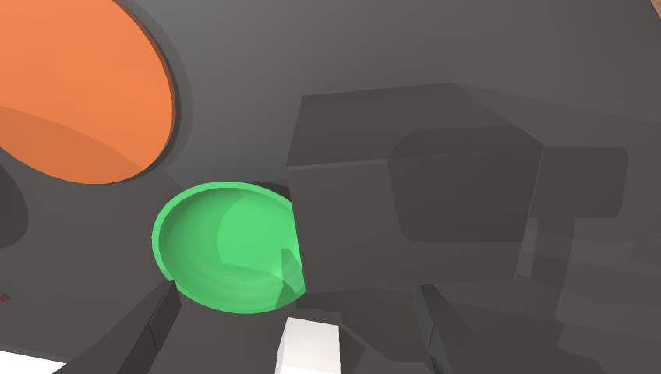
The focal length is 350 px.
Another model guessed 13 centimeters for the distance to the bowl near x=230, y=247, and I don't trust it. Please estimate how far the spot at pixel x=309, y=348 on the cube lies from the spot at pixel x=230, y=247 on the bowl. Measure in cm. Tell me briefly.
Roughly 7.3 centimeters.

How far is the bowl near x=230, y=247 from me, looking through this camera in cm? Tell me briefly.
About 18.1 centimeters from the camera.

